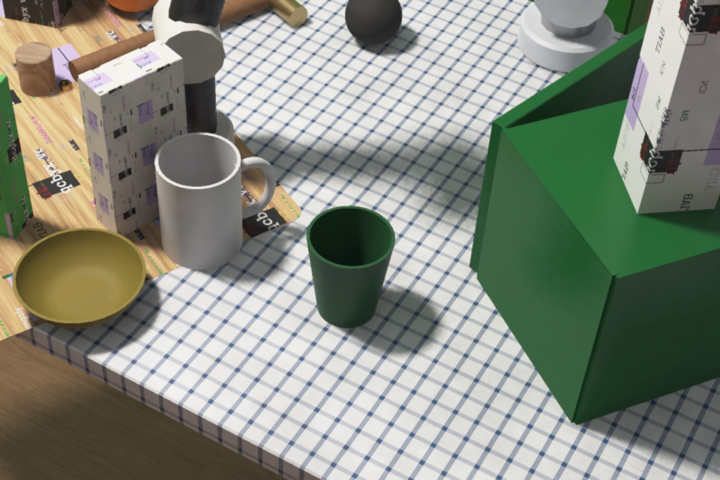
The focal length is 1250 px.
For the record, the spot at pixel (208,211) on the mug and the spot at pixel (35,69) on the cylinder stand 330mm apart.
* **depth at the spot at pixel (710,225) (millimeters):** 1011
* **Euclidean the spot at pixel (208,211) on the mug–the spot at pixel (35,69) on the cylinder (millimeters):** 330
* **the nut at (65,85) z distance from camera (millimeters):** 1395
